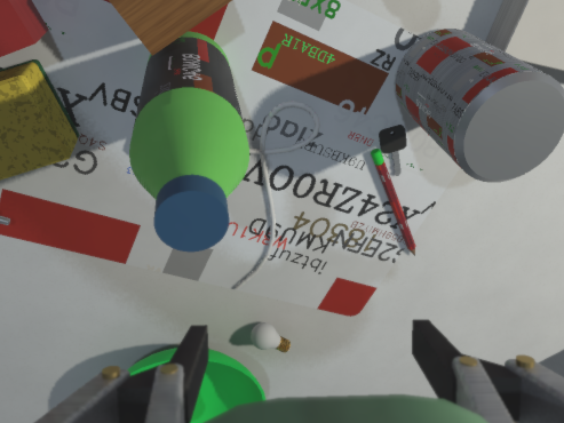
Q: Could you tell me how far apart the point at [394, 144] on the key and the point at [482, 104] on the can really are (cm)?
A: 13.2cm.
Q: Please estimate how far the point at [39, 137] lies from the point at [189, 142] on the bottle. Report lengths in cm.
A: 16.2cm.
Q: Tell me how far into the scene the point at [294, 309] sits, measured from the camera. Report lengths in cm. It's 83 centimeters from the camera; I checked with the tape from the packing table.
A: 83cm.
